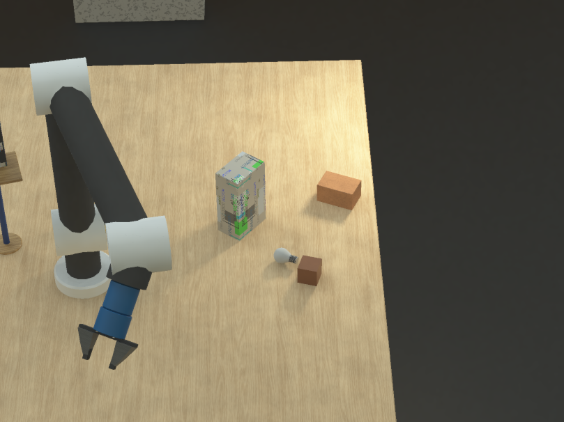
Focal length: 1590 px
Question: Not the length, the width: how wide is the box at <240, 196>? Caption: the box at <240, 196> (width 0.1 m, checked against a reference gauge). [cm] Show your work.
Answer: Actual span = 10.0 cm (as stated)
So the width is 10.0 cm.
